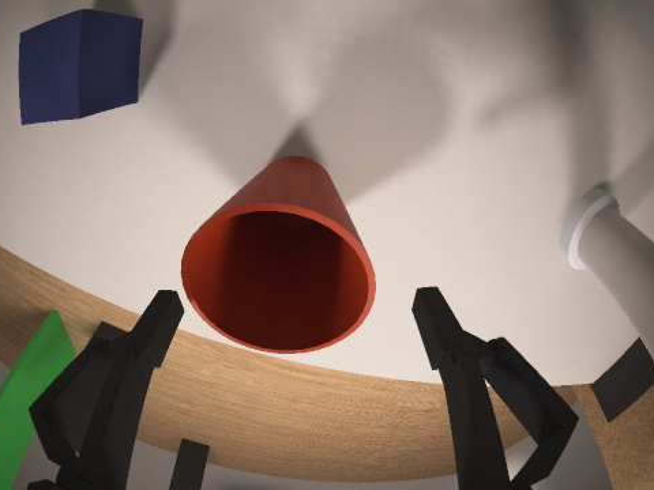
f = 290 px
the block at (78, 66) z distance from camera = 8.9 centimeters.
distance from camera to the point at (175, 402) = 184.1 centimeters.
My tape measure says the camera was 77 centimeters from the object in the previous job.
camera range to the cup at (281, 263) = 18.4 centimeters.
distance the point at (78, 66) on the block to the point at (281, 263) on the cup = 17.6 centimeters.
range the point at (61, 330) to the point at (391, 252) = 232 centimeters.
